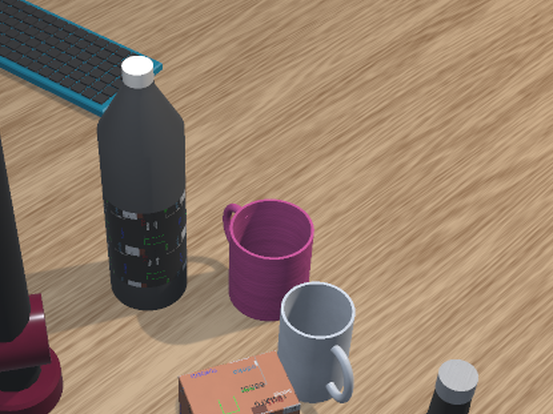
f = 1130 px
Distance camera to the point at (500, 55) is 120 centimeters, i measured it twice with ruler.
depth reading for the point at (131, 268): 89.6 centimeters
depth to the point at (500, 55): 120 centimeters
